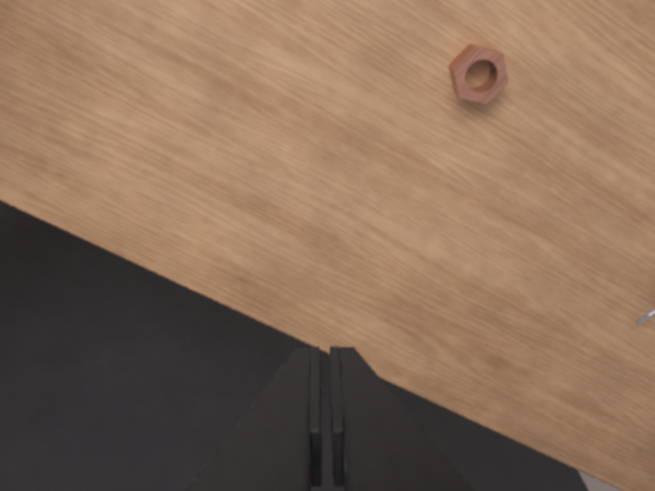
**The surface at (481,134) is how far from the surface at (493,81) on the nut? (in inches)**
1.6

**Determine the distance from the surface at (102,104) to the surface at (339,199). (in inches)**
6.8

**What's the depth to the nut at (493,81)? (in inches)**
15.9

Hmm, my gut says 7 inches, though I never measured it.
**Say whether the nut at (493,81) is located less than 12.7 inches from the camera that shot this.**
no

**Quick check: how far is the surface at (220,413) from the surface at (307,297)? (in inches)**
9.3

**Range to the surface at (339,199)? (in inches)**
17.7

